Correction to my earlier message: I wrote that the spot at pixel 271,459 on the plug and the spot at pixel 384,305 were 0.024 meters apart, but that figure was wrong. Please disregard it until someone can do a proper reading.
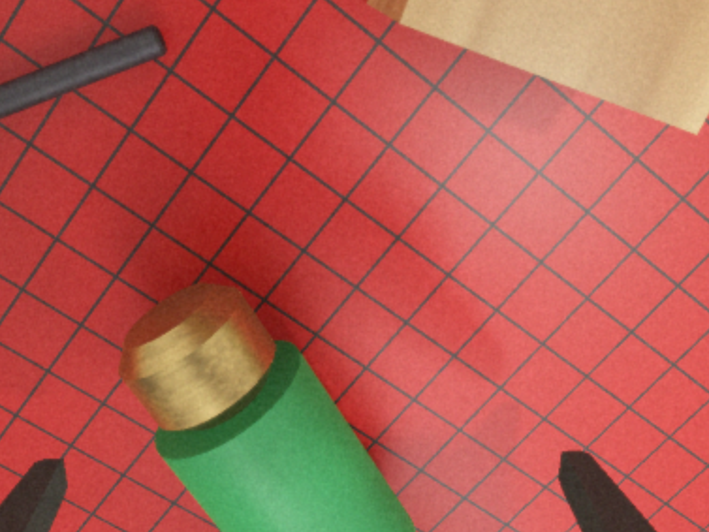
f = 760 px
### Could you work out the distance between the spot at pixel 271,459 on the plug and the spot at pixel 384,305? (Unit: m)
0.029 meters

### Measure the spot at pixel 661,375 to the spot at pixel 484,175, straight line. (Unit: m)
0.043 meters

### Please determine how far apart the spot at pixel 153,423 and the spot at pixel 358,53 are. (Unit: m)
0.062 meters

